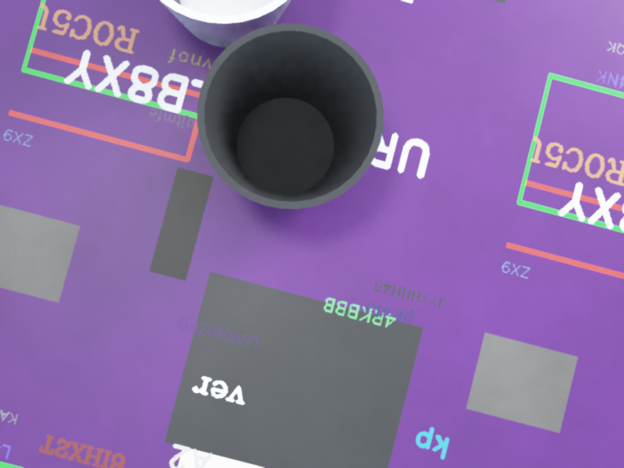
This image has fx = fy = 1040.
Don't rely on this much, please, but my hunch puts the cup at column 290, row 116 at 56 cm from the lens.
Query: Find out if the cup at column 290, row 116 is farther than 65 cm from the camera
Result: No
